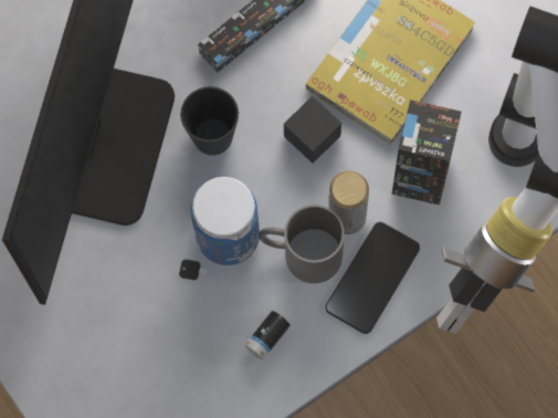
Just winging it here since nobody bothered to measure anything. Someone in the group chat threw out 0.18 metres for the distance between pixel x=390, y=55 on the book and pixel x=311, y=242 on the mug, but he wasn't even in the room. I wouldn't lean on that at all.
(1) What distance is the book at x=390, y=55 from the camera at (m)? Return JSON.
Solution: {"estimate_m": 2.63}
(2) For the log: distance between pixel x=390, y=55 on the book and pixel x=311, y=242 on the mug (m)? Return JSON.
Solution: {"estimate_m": 0.29}
